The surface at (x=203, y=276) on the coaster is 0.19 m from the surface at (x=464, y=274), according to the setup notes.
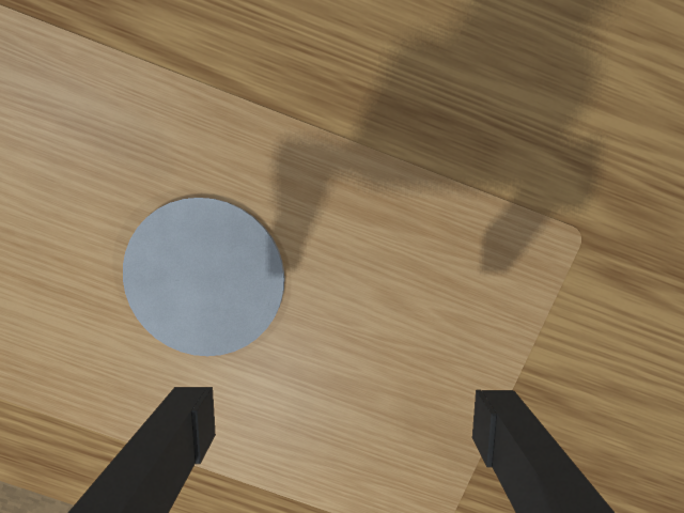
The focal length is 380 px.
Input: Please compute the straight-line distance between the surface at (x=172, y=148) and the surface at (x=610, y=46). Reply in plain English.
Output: I get 0.308 m.
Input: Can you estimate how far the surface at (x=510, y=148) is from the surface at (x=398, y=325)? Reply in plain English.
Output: Straight line: 0.15 m.
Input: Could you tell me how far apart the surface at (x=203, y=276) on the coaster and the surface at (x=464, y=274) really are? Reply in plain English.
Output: I'll go with the given 0.19 m.
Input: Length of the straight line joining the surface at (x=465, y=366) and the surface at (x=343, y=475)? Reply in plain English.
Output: 0.131 m
